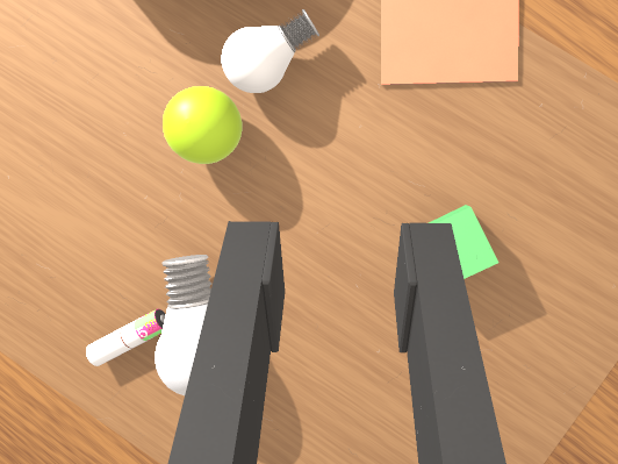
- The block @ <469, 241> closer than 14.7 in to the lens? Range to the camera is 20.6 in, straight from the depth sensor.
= No.
